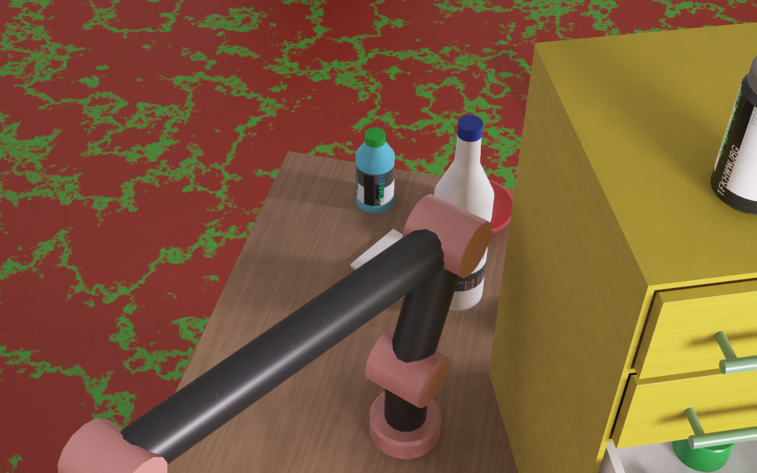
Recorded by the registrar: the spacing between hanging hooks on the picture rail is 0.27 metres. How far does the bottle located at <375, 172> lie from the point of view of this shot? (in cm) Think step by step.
True span ≈ 5.5 cm
Edge pixels: (356, 170), (394, 170)
Span in pixels = 394 − 356 = 38 px
Focal length ≈ 1000 px
Distance = focal length × true span ÷ span in pixels = 1000 × 5.5 ÷ 38 = 144.7 cm
